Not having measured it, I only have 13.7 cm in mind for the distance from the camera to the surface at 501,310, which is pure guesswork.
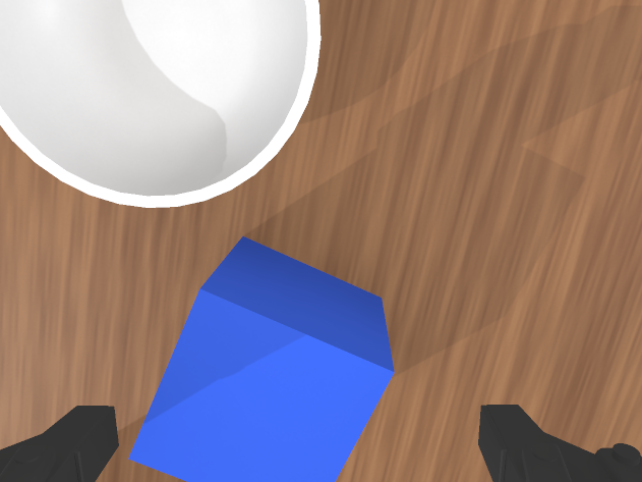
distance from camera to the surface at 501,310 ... 16.1 cm
